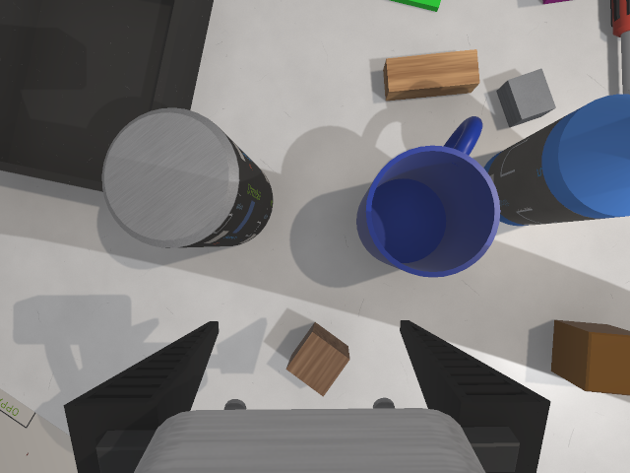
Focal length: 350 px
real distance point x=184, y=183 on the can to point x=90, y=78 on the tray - 20cm
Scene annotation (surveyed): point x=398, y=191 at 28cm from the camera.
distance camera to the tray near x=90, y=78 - 30cm
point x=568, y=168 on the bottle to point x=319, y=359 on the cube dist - 19cm
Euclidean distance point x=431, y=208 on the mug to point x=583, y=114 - 12cm
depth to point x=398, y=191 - 28cm
